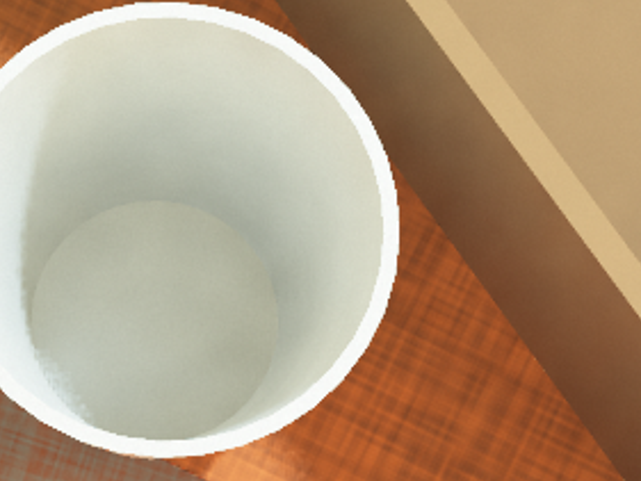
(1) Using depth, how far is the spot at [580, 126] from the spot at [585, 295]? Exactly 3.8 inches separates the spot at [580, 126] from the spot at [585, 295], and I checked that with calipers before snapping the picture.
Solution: 3.8 inches, going by the figure you gave.
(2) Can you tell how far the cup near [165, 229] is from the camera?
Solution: That's 26.8 inches.
